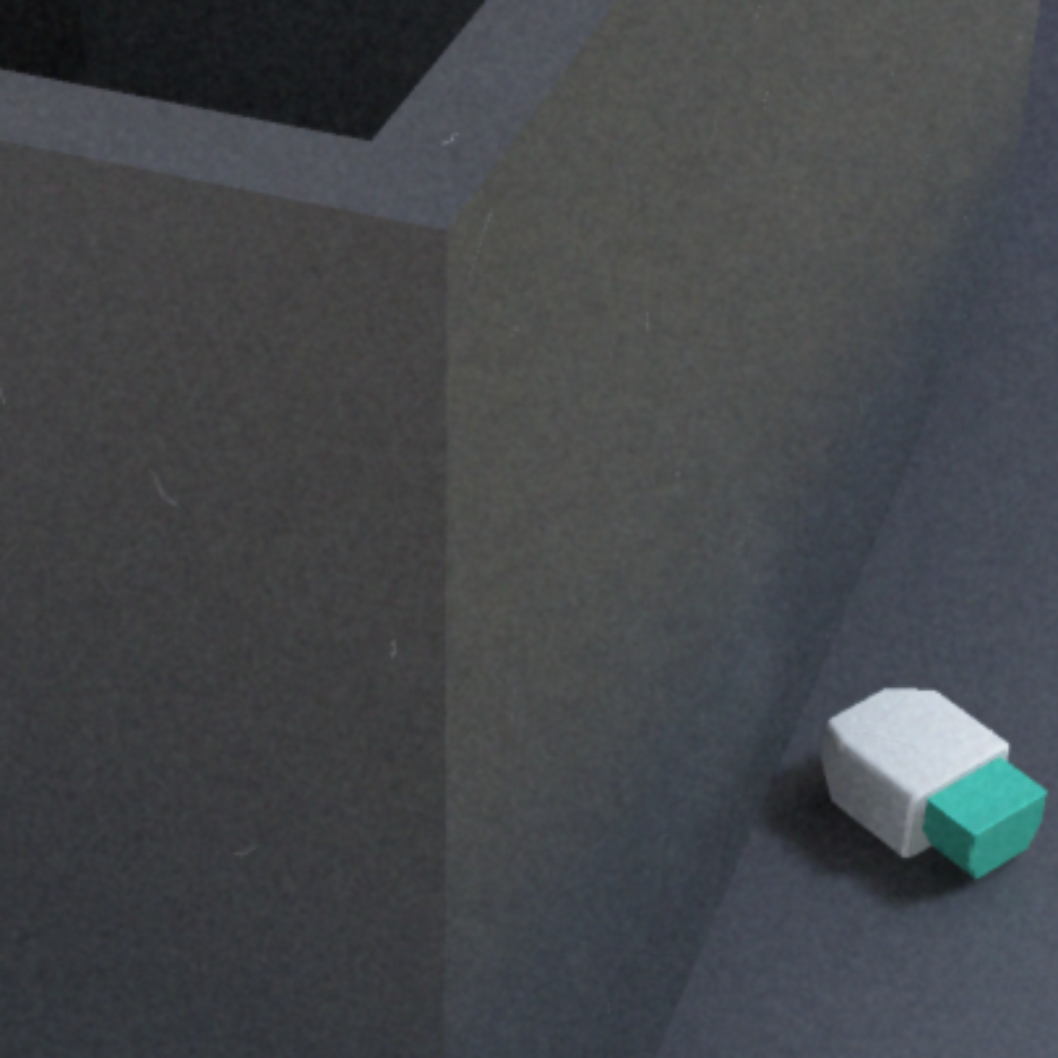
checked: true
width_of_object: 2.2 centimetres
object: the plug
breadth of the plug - 2.2 centimetres
